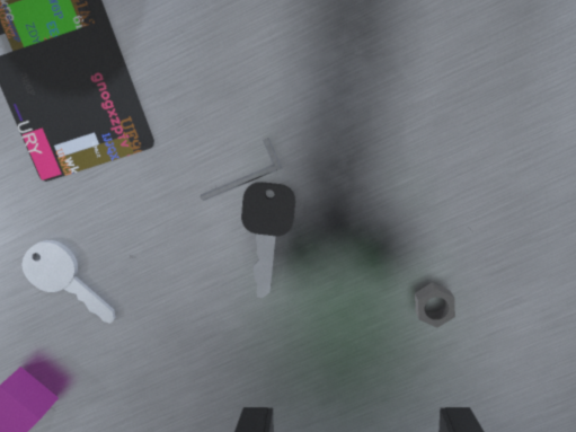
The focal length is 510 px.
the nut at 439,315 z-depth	22.9cm.
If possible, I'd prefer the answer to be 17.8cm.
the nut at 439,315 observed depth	22.9cm.
